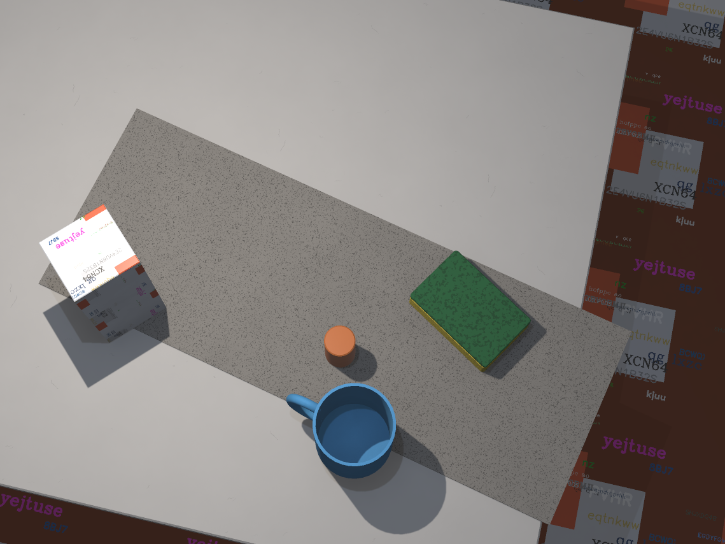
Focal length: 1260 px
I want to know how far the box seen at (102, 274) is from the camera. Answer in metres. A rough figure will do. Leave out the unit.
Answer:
1.2
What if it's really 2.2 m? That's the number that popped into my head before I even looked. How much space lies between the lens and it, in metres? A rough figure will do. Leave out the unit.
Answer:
1.2
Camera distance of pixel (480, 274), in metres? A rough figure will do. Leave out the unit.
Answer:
1.4
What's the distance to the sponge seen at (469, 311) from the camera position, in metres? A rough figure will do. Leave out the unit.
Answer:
1.4
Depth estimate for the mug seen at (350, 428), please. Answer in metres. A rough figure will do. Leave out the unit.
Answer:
1.4
